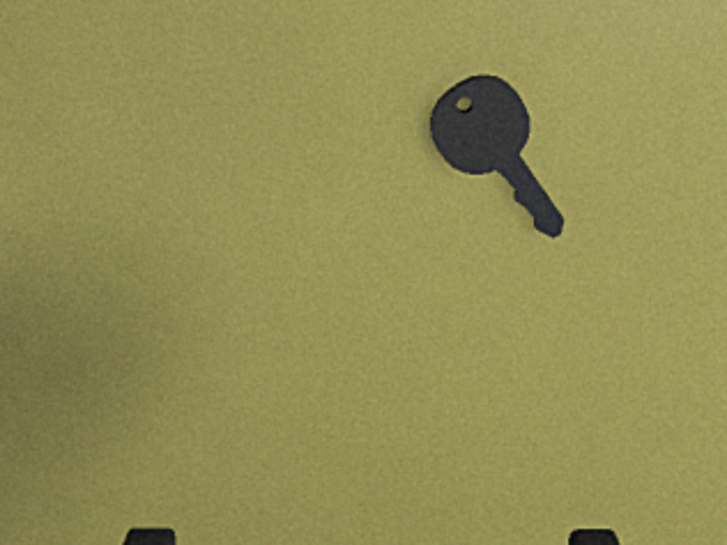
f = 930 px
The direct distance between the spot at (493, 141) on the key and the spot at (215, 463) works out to 129 millimeters.
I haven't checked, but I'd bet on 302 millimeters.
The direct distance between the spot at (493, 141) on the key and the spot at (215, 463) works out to 129 millimeters.
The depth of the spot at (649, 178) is 239 millimeters.
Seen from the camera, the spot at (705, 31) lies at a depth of 222 millimeters.
